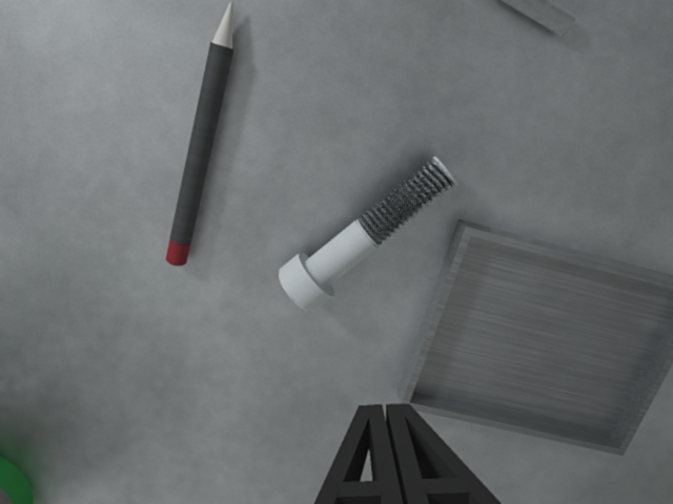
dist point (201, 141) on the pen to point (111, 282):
8 centimetres.
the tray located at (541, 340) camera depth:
26 centimetres.
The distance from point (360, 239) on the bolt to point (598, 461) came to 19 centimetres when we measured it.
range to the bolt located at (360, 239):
22 centimetres.
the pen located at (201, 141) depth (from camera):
22 centimetres.
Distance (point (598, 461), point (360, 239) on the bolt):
19 centimetres.
